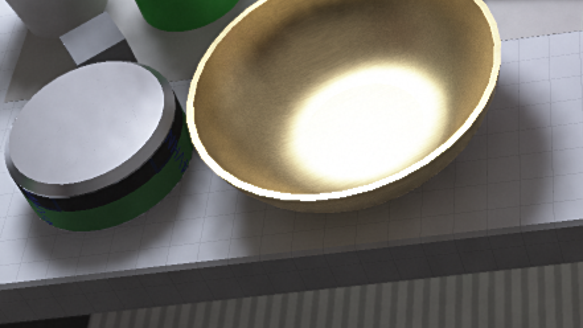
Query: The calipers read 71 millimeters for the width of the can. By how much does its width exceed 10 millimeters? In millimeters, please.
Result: 61
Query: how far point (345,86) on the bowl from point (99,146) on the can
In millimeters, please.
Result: 104
